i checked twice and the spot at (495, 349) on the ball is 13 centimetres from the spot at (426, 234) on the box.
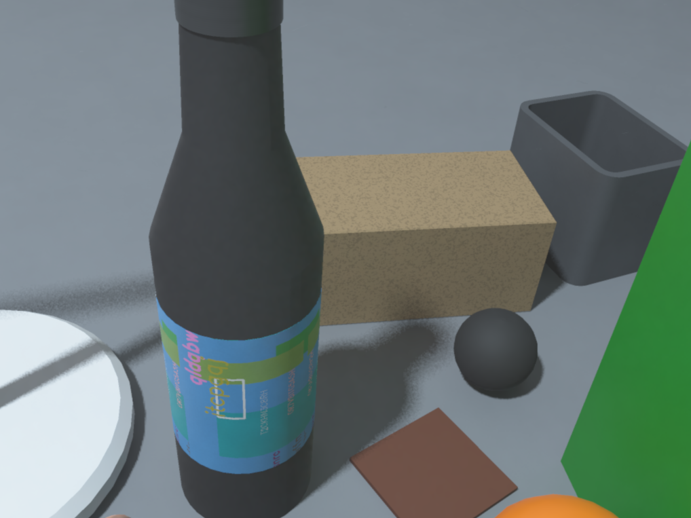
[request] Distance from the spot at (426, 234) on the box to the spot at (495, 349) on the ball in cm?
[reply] 13 centimetres.
